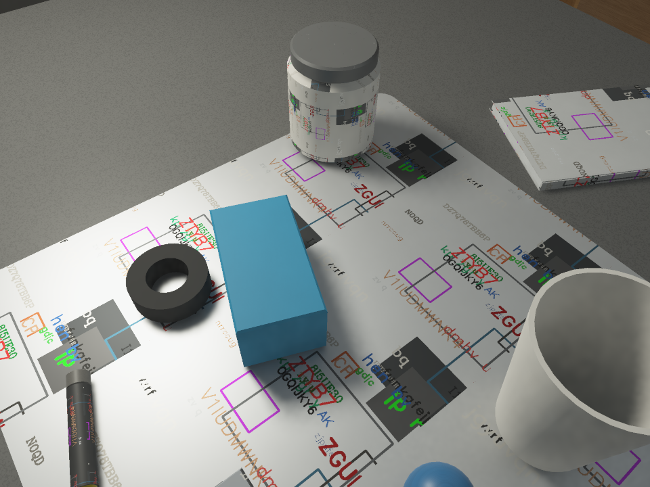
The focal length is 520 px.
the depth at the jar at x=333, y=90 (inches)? about 16.8 inches
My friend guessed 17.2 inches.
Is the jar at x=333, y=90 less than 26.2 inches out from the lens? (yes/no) yes
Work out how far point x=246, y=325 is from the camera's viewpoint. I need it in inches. about 12.9 inches
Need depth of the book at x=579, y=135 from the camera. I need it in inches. about 20.1 inches
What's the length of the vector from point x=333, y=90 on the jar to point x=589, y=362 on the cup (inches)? about 10.9 inches
